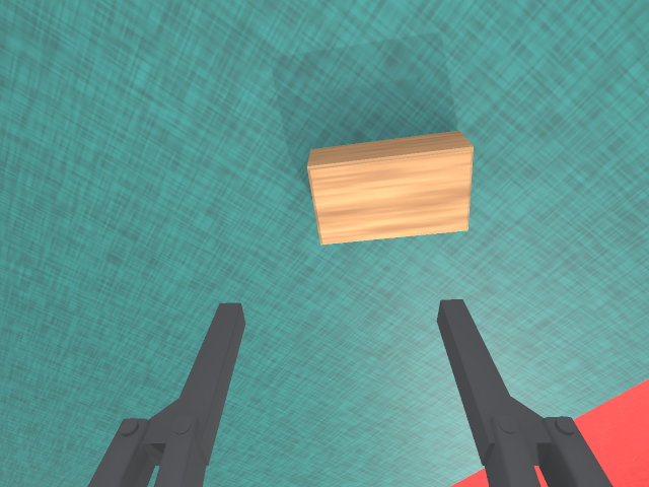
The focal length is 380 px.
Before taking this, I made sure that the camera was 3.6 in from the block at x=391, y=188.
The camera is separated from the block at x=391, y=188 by 3.6 in.
